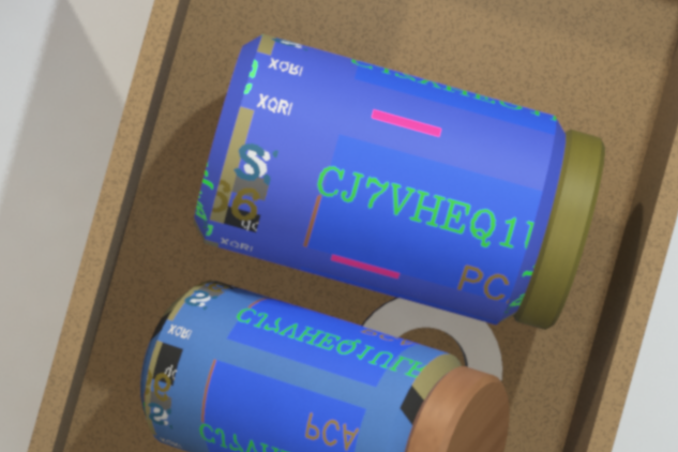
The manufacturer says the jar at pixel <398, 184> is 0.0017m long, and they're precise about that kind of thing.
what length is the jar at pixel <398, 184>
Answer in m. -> About 0.136m, going by the photo. Is 0.0017m a typo?
